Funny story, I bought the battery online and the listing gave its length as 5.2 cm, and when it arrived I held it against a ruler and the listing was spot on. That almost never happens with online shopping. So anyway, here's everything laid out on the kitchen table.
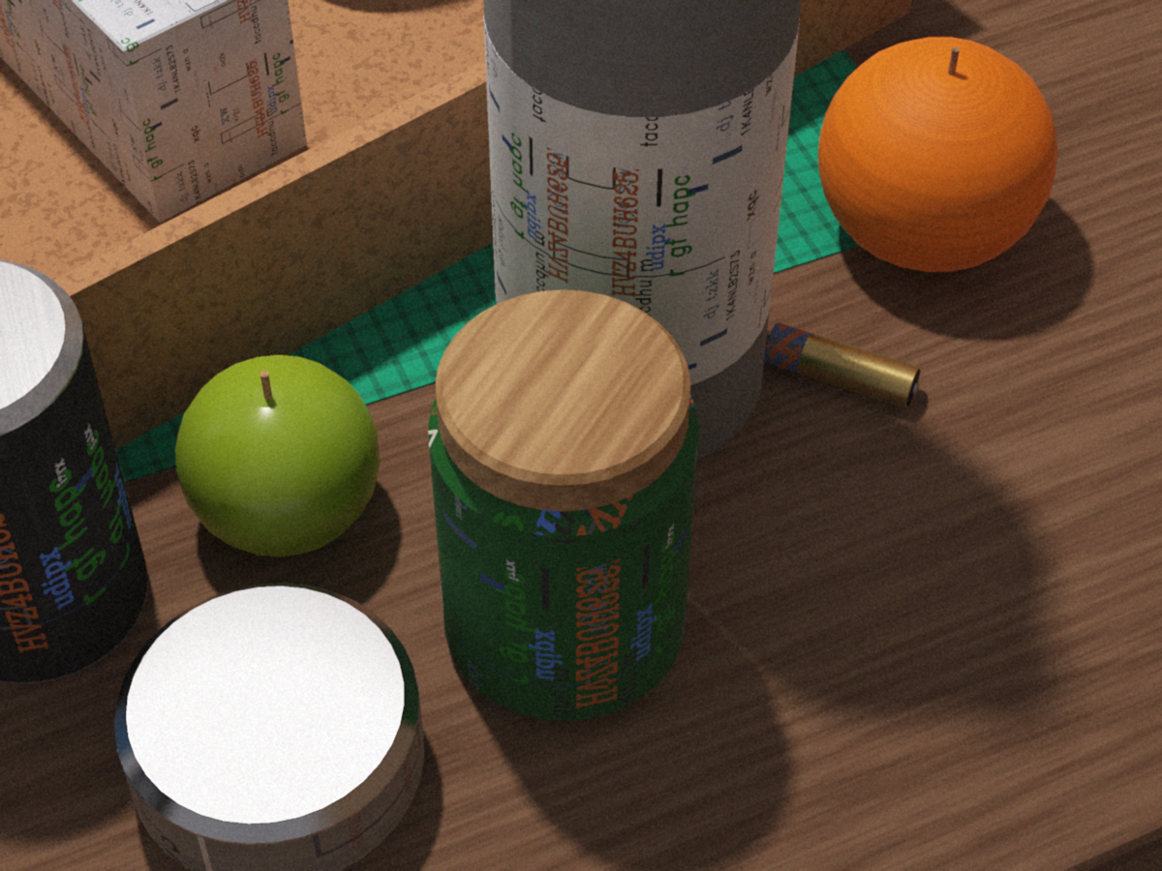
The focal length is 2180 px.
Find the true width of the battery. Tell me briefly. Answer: 1.4 cm
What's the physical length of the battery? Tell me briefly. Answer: It's 5.2 cm long.
